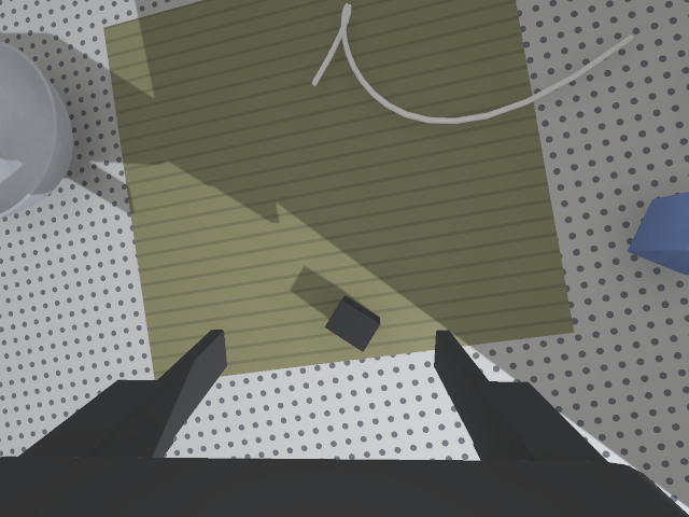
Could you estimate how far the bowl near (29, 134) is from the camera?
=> 28.2 centimetres
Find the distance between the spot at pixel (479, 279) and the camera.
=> 24 centimetres
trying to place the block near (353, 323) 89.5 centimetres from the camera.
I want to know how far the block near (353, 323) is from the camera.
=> 22.2 centimetres
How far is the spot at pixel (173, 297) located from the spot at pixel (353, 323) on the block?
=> 17.5 centimetres
